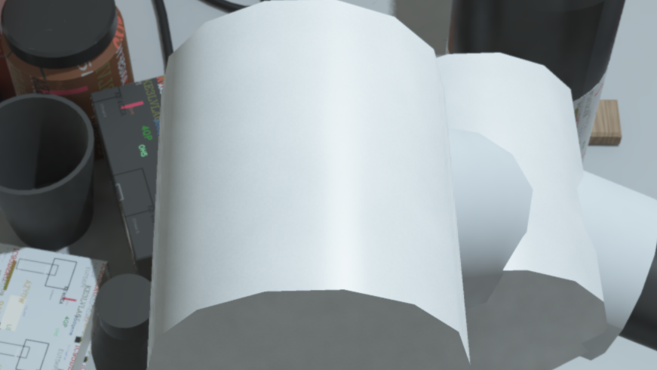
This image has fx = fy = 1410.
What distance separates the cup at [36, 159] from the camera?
0.879 metres
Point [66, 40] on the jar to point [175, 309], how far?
0.43 metres
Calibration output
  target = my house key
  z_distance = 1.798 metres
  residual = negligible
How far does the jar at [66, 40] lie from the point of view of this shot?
0.823 metres
